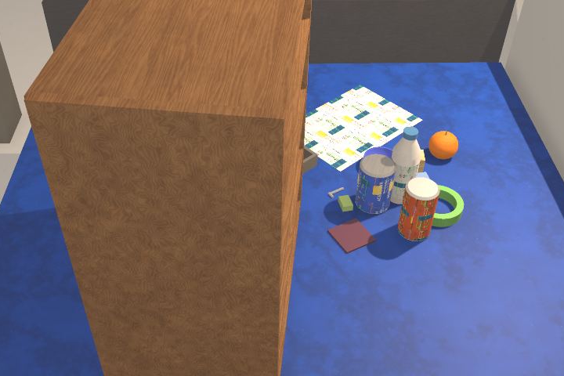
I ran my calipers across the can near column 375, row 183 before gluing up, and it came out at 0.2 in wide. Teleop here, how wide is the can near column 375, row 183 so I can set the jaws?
0.2 in can't be right. It looks like about 0.2 feet.
